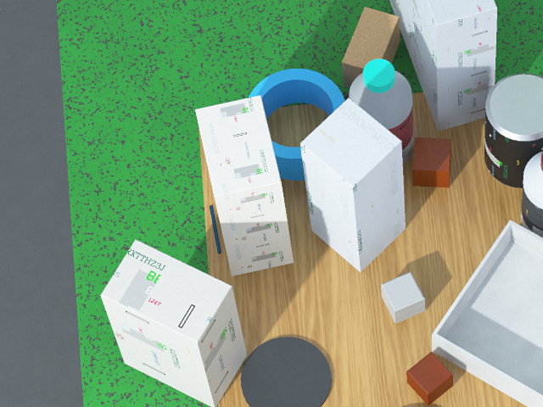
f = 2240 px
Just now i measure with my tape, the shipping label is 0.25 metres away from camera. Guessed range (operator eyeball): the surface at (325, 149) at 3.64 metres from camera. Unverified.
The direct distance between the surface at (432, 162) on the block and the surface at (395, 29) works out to 0.15 metres.
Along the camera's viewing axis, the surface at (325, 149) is 2.04 metres out.
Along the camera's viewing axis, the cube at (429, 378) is 2.1 metres out.
